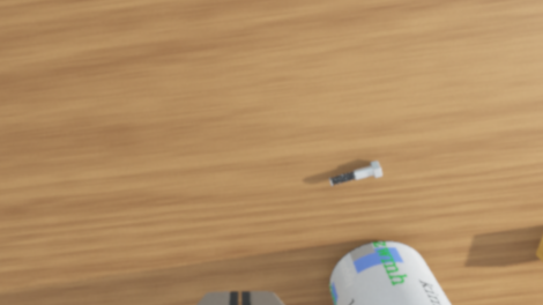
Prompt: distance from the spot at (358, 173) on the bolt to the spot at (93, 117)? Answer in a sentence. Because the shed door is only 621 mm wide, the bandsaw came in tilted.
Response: The vector from the spot at (358, 173) on the bolt to the spot at (93, 117) has a length of 159 mm.

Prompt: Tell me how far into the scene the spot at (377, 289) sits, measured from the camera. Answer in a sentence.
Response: The camera sees the spot at (377, 289) at a depth of 251 mm.

